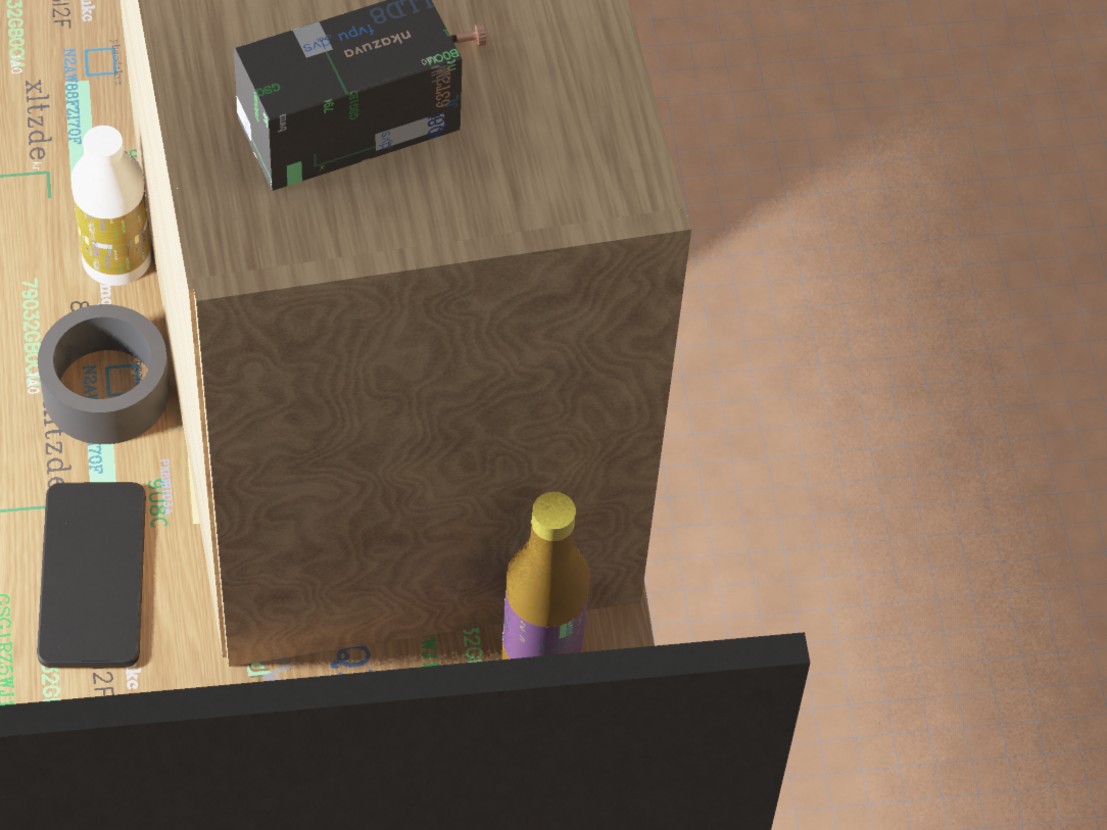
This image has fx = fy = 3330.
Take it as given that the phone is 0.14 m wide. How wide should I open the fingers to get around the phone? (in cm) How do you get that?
Physical size = 14.0 cm (as stated)
Answer: 14.0 cm
